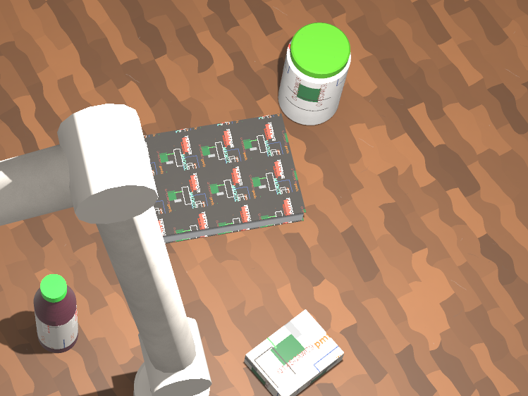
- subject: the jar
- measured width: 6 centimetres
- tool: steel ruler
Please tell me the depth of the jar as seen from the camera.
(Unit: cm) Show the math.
True span ≈ 6.0 cm (given)
Edge pixels: (284, 65), (344, 81)
Apparent span = √((344 - 284)² + (81 - 65)²) = 62 px
Focal length ≈ 1570 px
Depth = focal length · true span / apparent span = 1570 · 6.0 / 62 = 151.9 cm
